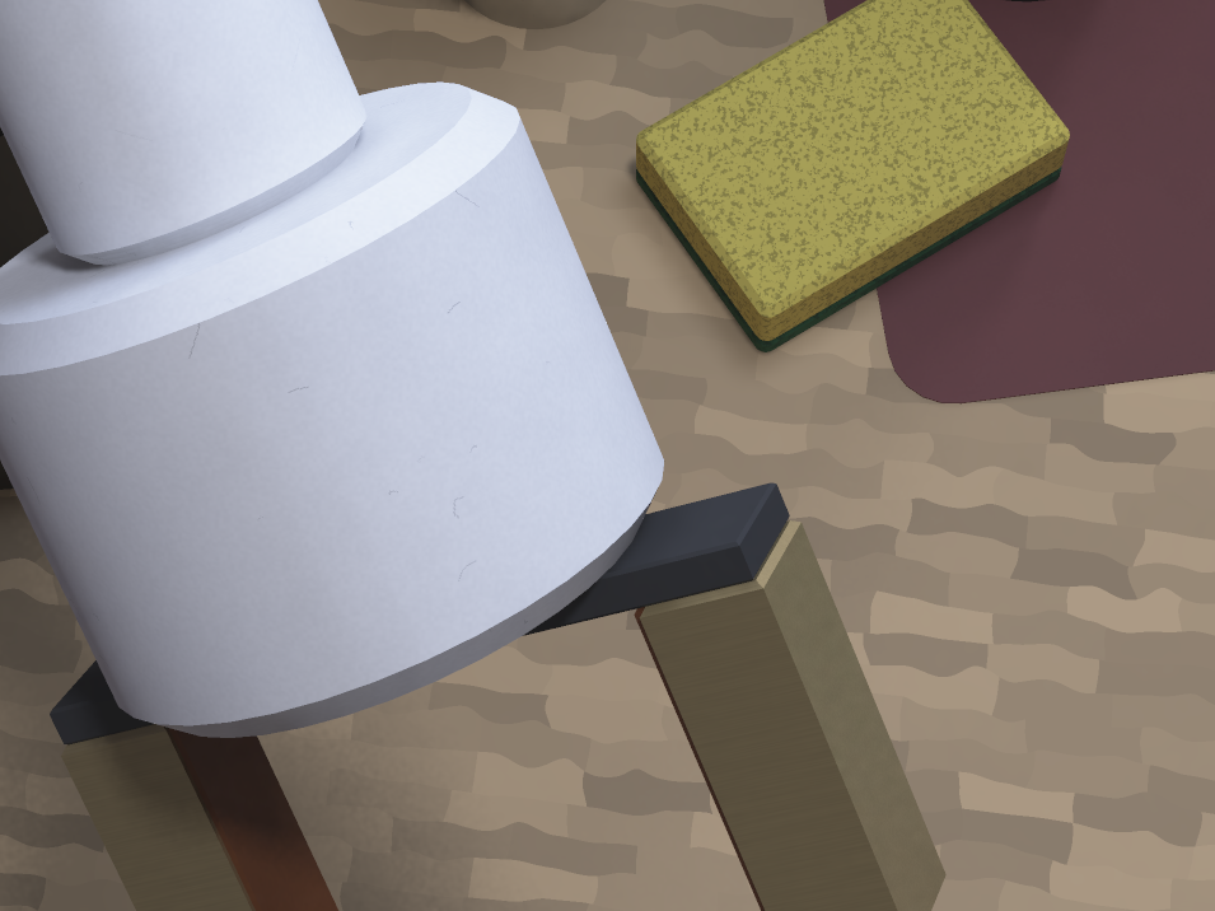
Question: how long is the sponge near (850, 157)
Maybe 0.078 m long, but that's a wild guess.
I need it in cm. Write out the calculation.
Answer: Distance from the camera ≈ 88.7 cm
Edge pixels: (687, 252), (1012, 58)
Size in pixels = √((1012 - 687)² + (252 - 58)²) = 378 px
Focal length ≈ 3580 px
Physical size = distance from the camera · size in pixels / focal length = 88.7 · 378 / 3580 = 9.4 cm
